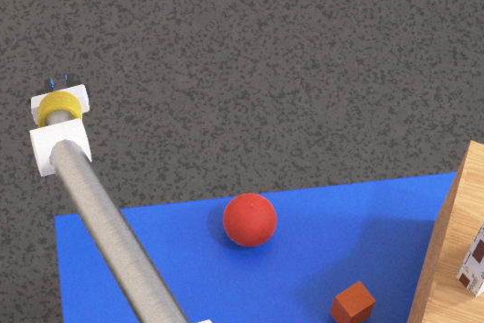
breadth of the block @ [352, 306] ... 0.06 m
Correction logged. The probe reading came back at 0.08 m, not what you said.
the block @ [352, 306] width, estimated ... 0.08 m
